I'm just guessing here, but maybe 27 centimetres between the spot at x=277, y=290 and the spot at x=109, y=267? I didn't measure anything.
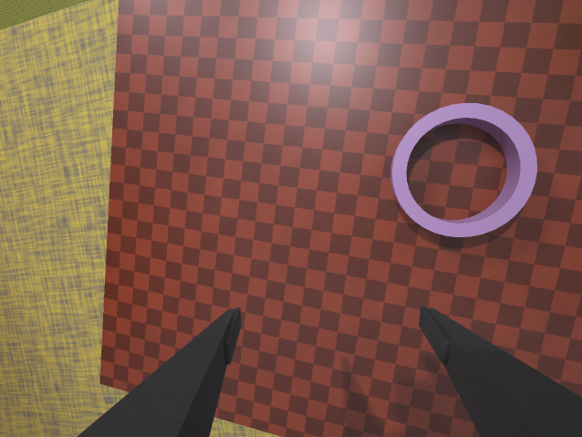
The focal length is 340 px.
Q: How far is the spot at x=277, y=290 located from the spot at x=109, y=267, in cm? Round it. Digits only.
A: 18
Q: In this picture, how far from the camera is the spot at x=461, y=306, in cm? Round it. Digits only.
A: 28
